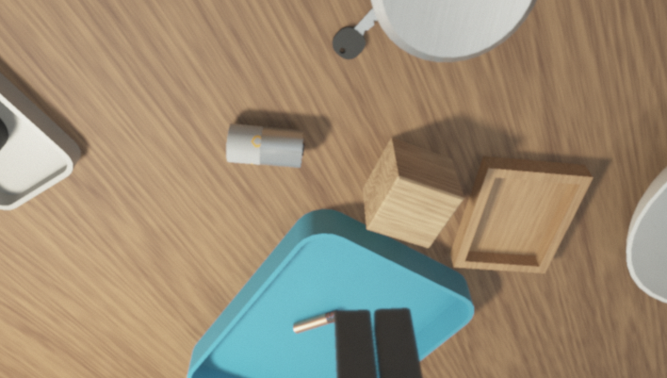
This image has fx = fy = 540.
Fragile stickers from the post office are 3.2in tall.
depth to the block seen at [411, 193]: 14in
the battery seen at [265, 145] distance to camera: 14.2in
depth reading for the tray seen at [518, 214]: 16.8in
